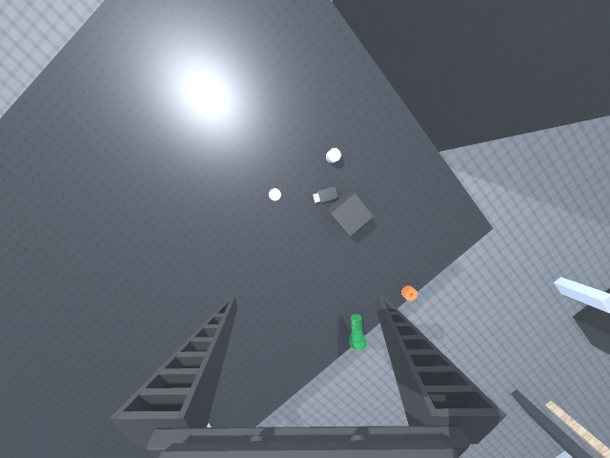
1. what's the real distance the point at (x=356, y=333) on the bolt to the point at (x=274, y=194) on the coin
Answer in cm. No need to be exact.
About 29 cm, straight-line.
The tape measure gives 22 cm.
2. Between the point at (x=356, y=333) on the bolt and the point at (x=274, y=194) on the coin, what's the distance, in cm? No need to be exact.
From what you told me, 22 cm.
